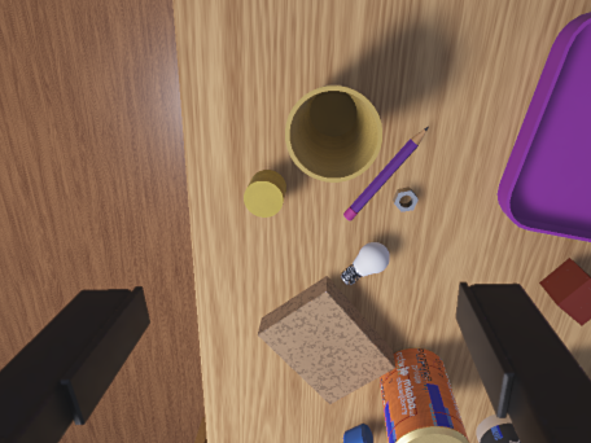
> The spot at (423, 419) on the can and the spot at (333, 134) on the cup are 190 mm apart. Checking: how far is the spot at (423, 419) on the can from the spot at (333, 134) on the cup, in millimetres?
No need to estimate: it's 190 mm.
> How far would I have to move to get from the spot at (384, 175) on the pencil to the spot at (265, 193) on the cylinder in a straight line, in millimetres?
I get 75 mm.
